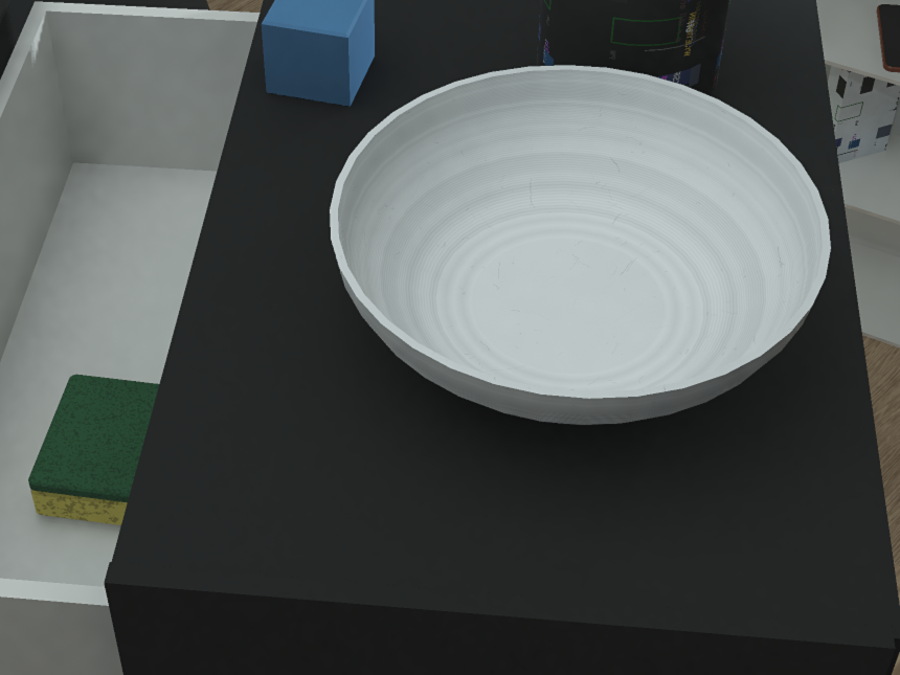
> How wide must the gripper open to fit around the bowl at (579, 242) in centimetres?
Approximately 18.1 cm
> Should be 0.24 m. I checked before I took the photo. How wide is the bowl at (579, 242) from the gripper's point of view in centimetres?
24 cm
